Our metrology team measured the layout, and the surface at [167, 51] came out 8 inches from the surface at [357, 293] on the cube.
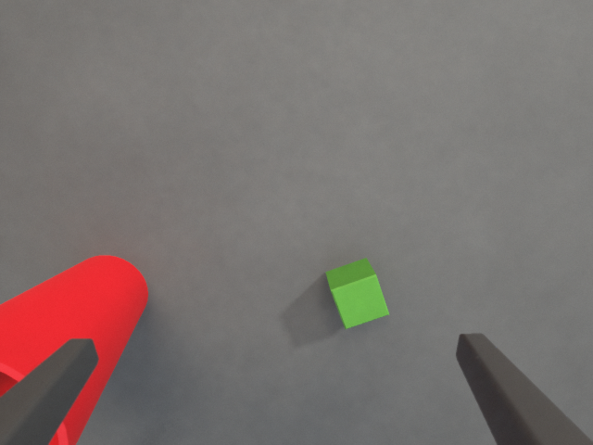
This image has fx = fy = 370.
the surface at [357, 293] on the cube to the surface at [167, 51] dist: 8 inches
